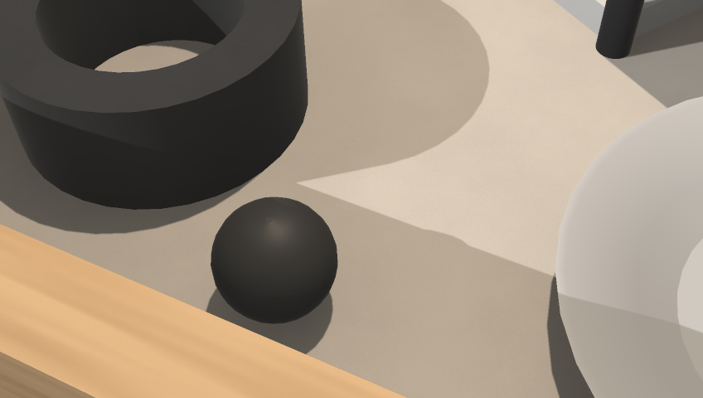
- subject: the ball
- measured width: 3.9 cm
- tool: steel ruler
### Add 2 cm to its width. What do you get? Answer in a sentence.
It works out to 5.9 cm.

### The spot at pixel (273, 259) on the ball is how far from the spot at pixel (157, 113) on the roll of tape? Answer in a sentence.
It comes to 6.7 cm.

